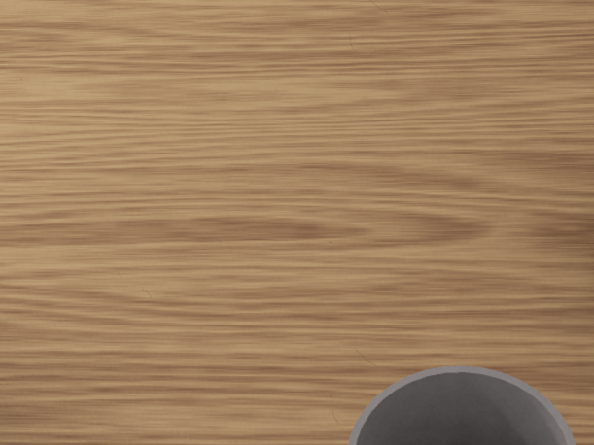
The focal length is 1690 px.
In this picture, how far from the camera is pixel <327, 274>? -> Pixel <327, 274> sits about 31 inches away.
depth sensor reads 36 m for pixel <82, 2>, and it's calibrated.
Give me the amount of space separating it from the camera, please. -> About 36.4 inches, going by the photo. Is 36 m a typo?
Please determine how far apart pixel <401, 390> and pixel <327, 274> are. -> About 5.9 inches, straight-line.
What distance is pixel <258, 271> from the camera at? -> 31.1 inches from the camera.
